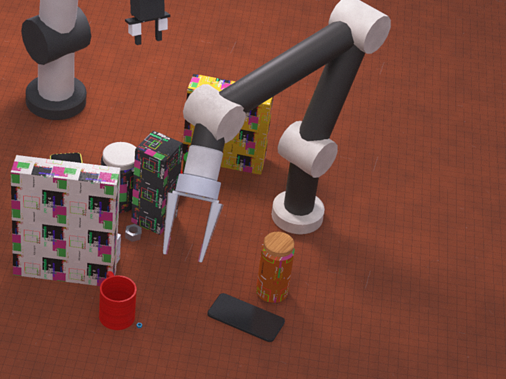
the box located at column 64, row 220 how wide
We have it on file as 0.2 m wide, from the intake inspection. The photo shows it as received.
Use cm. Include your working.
Actual span = 20.0 cm (from the question)
There's nothing to calculate: the width is 20.0 cm.
